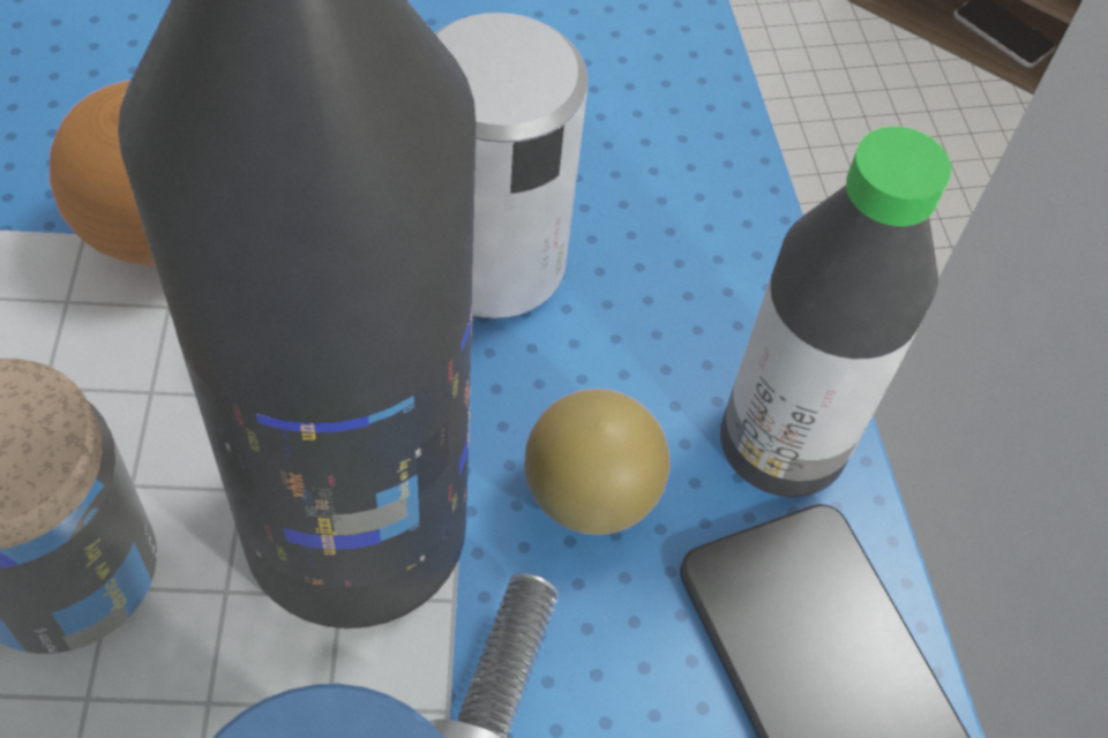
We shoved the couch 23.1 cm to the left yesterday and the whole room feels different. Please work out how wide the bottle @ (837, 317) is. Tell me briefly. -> It's about 5.3 cm across.
